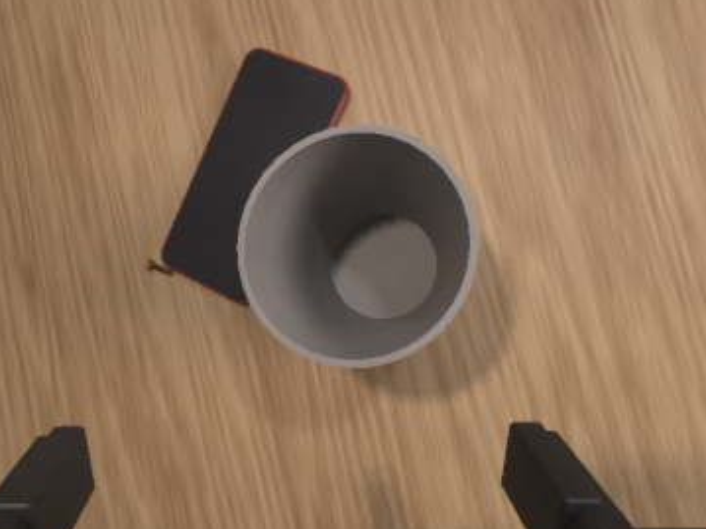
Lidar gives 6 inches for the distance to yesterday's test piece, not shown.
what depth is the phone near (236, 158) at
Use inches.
12.3 inches
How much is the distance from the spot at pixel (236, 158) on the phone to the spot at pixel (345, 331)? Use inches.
5.2 inches
